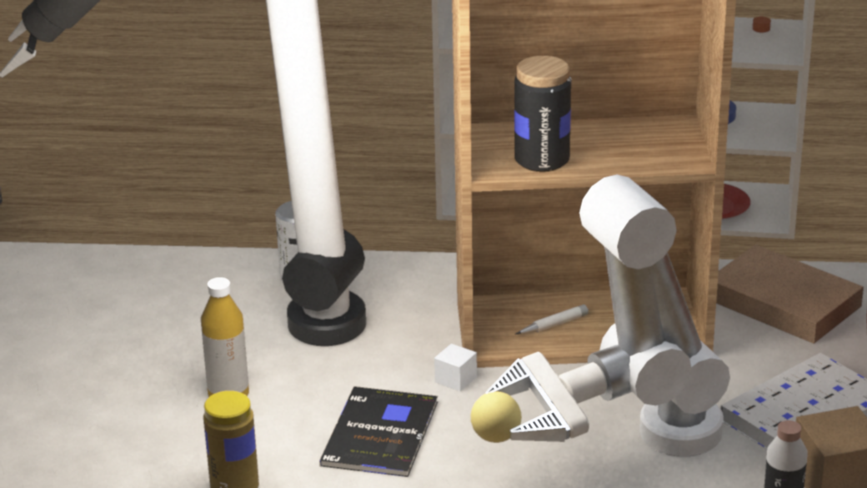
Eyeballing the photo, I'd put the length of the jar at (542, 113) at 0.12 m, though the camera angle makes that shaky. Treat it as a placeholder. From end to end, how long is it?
0.16 m
